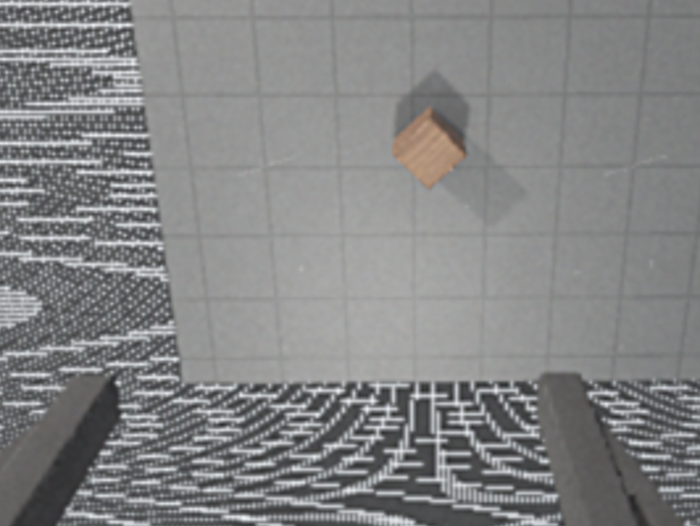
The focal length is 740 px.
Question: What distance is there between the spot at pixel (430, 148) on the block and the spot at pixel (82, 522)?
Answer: 153.5 cm

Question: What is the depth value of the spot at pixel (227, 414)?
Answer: 151.8 cm

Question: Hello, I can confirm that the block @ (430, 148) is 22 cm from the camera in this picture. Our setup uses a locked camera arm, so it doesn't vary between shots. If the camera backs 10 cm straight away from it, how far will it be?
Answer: 32 cm

